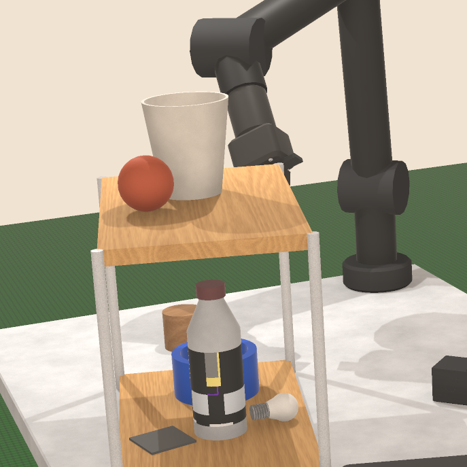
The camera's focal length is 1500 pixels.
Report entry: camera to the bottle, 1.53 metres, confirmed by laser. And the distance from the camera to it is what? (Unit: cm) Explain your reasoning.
Distance from the camera = 153.0 cm (as stated)
So the depth is 153.0 cm.
